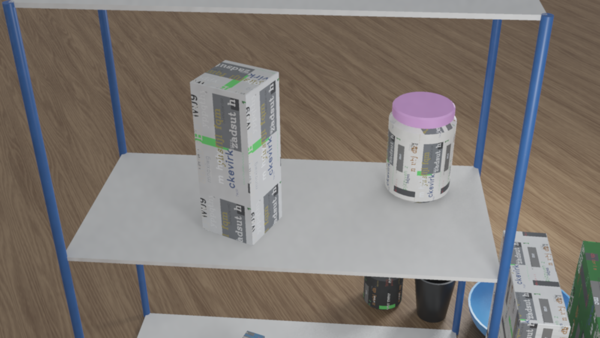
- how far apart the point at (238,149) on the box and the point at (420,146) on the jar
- about 23.5 cm
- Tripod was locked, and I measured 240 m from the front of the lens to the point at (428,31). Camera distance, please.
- Roughly 236.9 cm. The 240 m figure must have the wrong number or unit.
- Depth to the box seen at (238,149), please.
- about 83.8 cm
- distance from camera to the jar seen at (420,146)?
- about 92.7 cm
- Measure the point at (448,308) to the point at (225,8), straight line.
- about 75 cm
